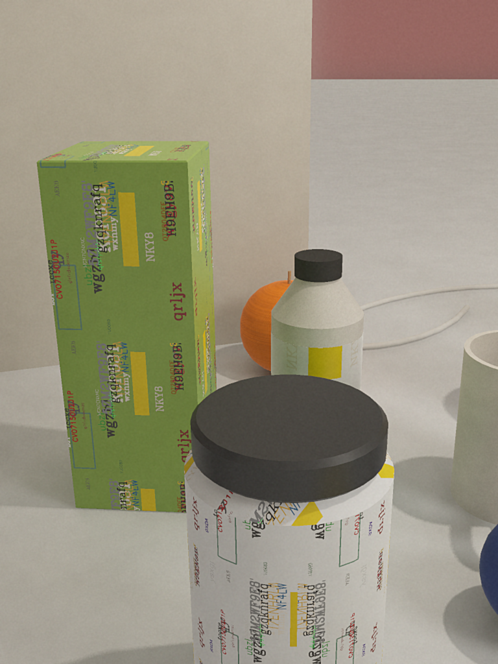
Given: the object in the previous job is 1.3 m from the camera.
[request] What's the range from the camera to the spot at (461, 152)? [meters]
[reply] 1.723
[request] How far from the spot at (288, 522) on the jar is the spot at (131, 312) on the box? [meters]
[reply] 0.183
